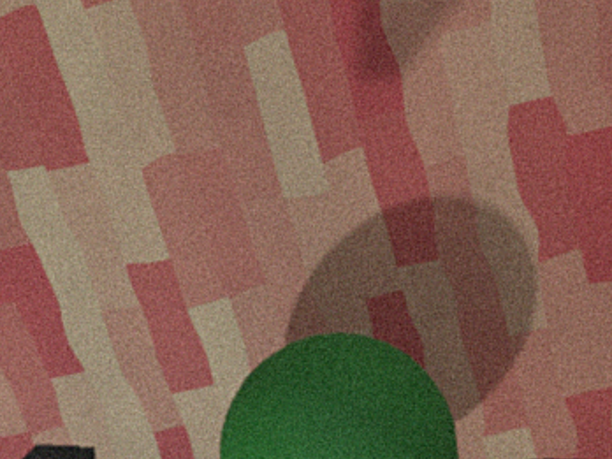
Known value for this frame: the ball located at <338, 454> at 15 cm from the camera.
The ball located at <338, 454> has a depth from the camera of 15 cm.
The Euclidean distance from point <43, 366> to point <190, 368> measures 4 cm.
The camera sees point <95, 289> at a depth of 20 cm.
